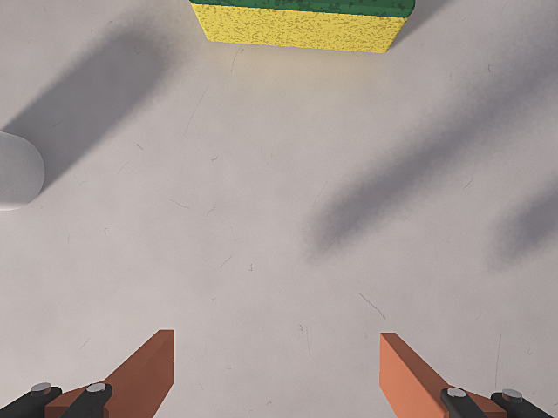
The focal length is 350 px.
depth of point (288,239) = 185 millimeters
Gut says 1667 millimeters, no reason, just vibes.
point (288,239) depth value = 185 millimeters
